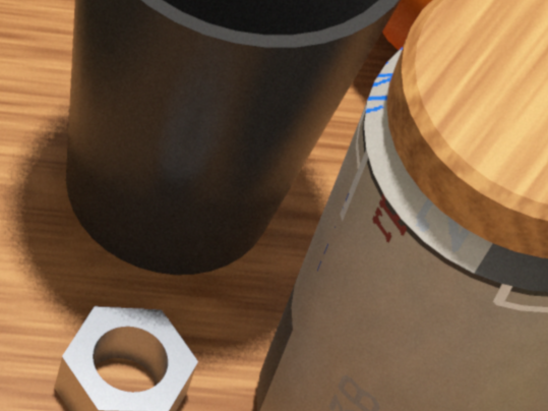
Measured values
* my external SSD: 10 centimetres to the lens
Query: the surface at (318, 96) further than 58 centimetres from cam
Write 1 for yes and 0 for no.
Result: 0
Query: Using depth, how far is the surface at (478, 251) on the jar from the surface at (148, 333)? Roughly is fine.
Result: 11 centimetres.
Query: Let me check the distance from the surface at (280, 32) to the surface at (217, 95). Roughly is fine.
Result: 7 centimetres.
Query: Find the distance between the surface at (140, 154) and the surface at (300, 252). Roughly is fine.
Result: 7 centimetres.
